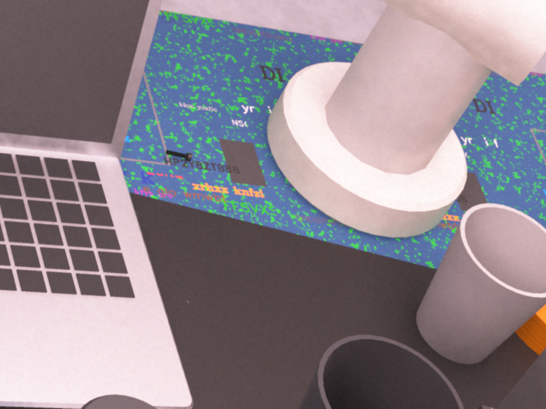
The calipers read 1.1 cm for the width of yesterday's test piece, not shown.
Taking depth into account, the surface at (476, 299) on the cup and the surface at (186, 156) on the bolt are 21.8 cm apart.
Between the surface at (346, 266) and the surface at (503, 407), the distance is 34.4 cm.
